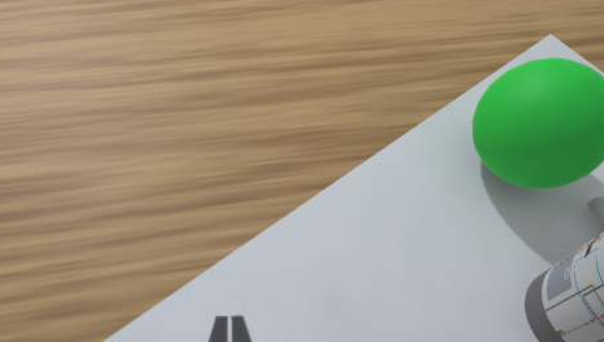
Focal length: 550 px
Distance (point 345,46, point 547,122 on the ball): 136 mm
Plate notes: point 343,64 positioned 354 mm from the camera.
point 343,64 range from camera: 354 mm
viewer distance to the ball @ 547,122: 275 mm
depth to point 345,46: 363 mm
